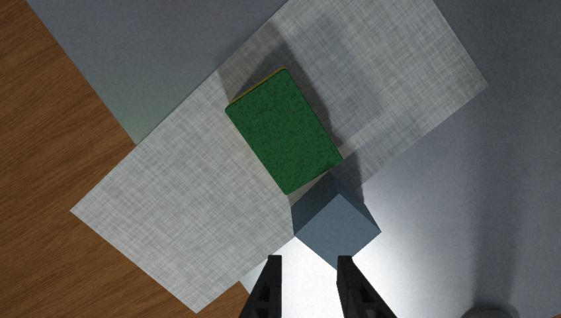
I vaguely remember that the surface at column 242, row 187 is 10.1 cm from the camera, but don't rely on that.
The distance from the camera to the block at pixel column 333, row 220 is 34 cm.
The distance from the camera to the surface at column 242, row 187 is 39.5 cm.
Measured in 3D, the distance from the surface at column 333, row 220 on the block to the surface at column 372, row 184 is 8.9 cm.
